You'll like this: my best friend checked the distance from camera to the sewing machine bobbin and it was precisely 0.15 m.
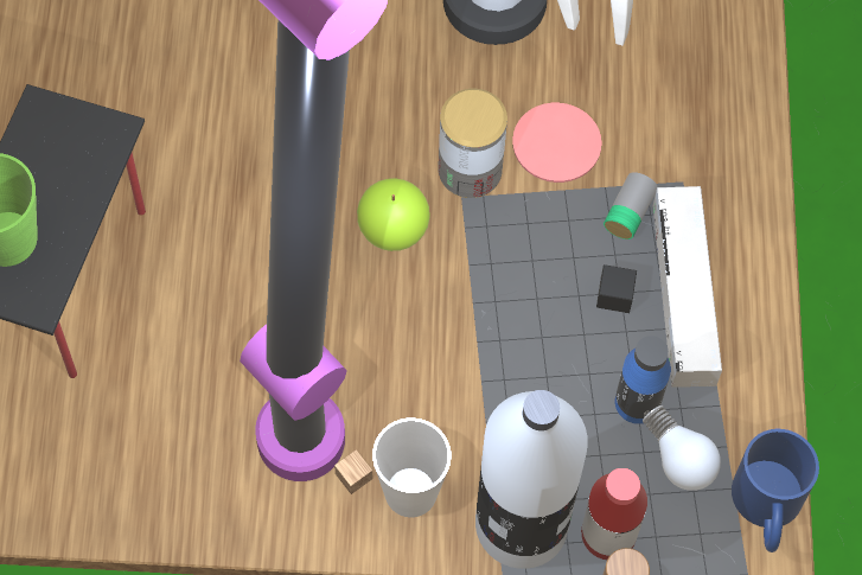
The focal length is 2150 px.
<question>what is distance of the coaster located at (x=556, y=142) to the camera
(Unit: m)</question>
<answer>2.23 m.</answer>
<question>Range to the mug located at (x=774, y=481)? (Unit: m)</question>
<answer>2.04 m.</answer>
